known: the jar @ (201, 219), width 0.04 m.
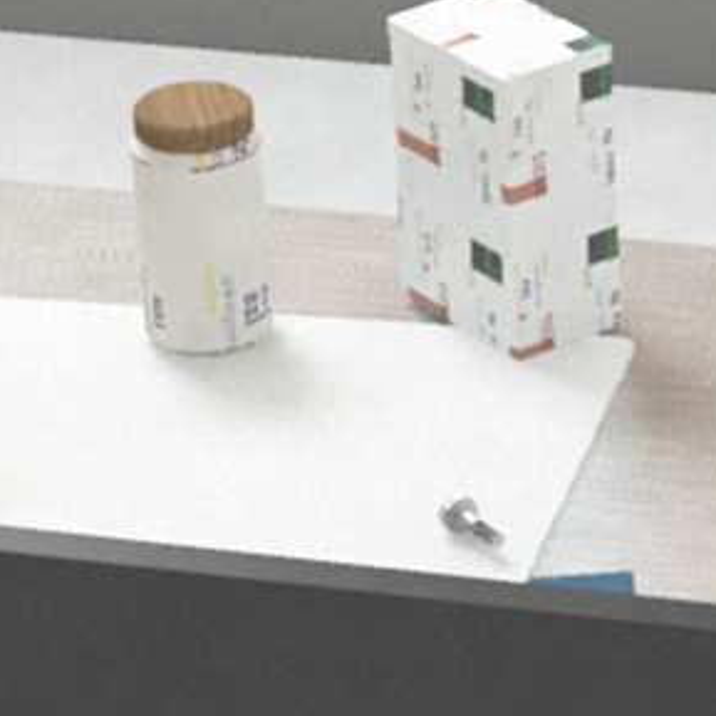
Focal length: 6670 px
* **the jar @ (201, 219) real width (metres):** 0.04
